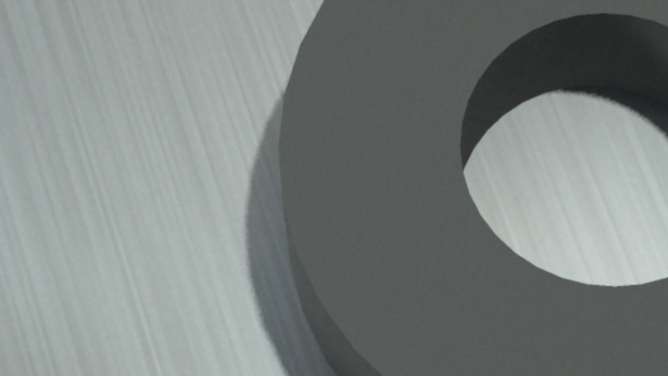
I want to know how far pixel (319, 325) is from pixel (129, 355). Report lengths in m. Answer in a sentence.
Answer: They're about 0.024 m apart.
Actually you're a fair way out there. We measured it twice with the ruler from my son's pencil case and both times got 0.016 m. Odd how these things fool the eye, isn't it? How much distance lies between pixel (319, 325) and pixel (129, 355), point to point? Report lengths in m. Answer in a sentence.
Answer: The stated value is 0.016 m.
